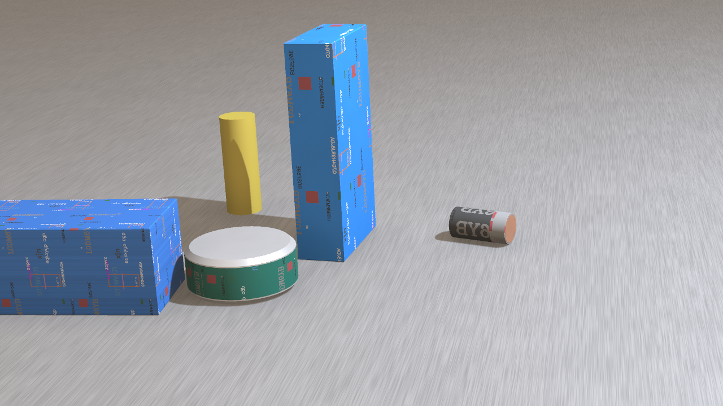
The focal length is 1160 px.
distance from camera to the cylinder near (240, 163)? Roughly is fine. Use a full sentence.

The cylinder near (240, 163) has a depth from the camera of 105 cm.

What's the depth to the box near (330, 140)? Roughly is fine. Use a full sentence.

Seen from the camera, the box near (330, 140) lies at a depth of 90 cm.

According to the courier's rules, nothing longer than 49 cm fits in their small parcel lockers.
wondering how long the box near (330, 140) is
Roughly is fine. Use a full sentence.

The span of the box near (330, 140) along its longest direction is 19 cm.

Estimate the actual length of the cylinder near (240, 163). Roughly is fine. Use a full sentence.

The overall length of the cylinder near (240, 163) works out to 9 cm.

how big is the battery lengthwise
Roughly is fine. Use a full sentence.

The true length of the battery, not its pixel size, is 6 cm.

